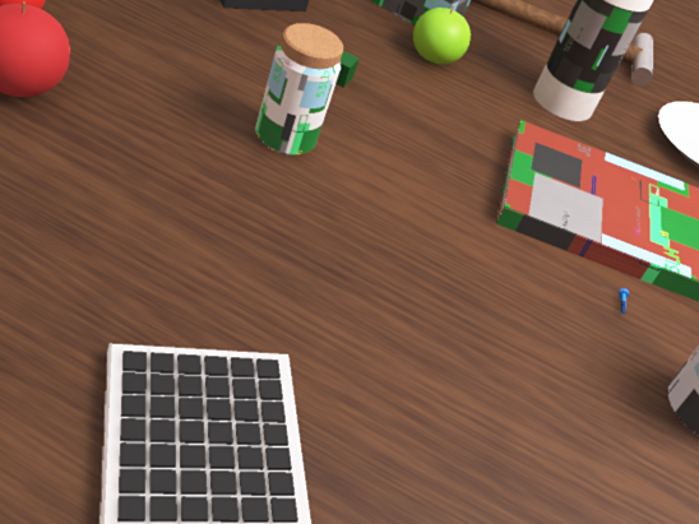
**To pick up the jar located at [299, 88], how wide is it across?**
0.058 m

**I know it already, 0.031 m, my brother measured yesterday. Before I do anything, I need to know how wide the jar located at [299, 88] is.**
0.031 m

